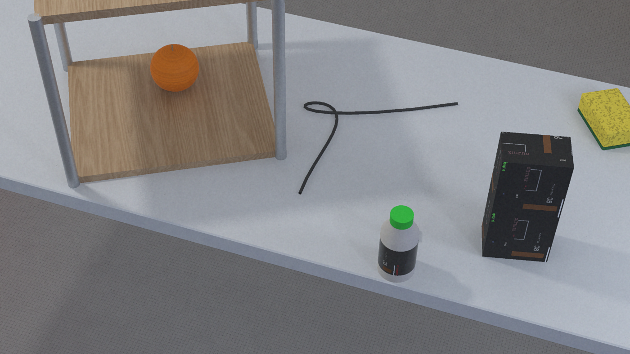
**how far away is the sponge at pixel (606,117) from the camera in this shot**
1.47 meters

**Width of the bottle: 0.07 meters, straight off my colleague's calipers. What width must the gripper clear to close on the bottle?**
0.07 meters

